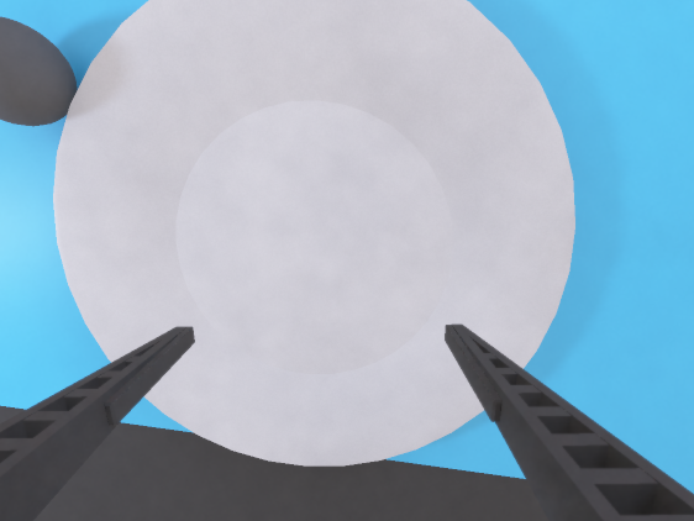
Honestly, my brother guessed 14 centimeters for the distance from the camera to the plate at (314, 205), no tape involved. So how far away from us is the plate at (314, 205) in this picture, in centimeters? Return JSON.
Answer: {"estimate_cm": 18}
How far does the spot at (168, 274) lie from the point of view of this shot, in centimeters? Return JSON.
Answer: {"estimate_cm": 19.1}
